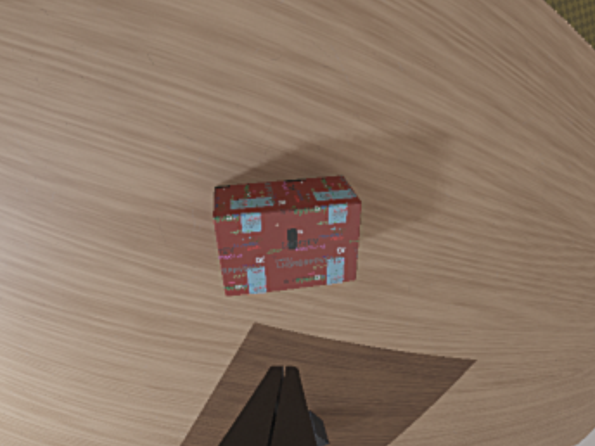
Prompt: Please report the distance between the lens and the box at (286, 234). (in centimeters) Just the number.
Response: 23.5

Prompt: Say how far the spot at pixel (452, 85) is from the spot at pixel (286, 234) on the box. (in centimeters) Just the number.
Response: 15.9

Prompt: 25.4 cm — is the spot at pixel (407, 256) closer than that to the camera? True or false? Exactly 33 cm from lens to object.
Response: false

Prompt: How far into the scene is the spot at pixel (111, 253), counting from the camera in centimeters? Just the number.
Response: 27.7

